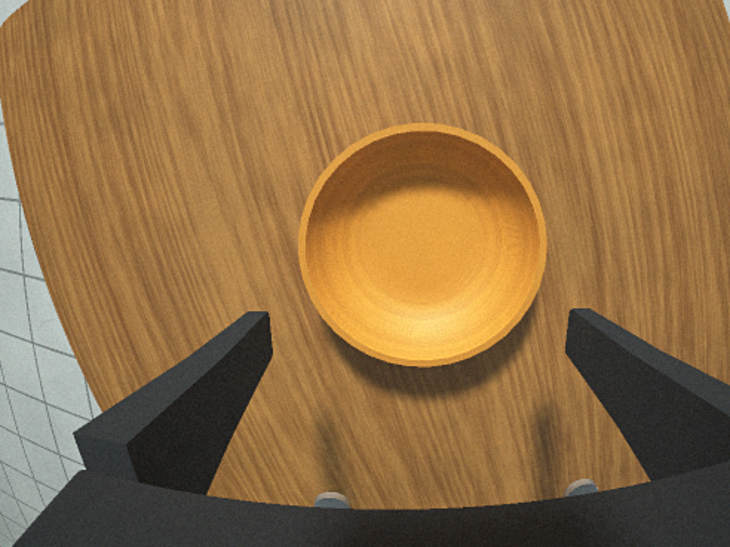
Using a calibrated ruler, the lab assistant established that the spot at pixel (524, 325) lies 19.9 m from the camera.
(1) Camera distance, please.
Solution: About 19.9 centimetres, going by the photo. Is 19.9 m a typo?
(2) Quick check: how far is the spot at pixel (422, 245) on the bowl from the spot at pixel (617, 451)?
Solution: 16.6 centimetres.
